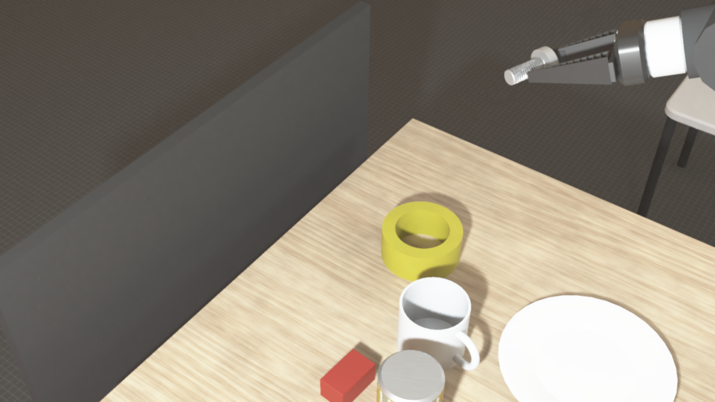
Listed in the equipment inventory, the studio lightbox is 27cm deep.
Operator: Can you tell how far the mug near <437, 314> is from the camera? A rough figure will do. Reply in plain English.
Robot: 113cm or so.
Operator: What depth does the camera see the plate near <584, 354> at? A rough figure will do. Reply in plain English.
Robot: The depth is 110cm.
